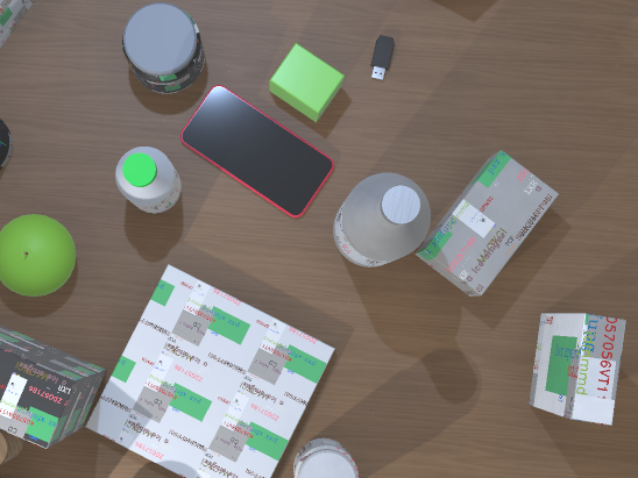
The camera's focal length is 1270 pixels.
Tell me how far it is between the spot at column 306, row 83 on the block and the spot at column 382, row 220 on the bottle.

~25.7 centimetres

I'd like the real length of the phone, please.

Around 14.8 centimetres, longest side.

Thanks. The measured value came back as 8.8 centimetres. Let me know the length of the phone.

8.8 centimetres.

